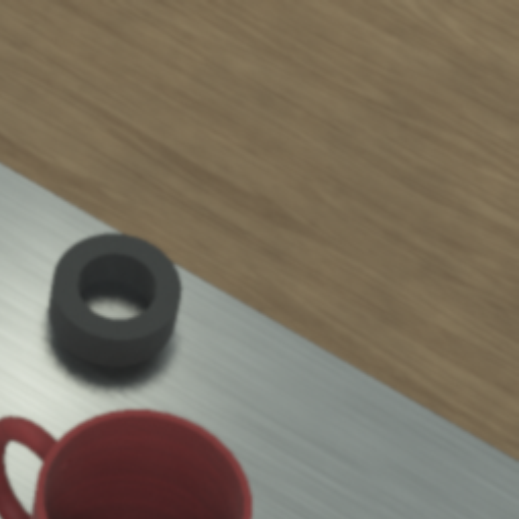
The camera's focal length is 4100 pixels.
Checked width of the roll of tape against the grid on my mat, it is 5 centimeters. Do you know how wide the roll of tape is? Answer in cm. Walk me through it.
Real span = 5.0 cm (as stated)
Answer: 5.0 cm
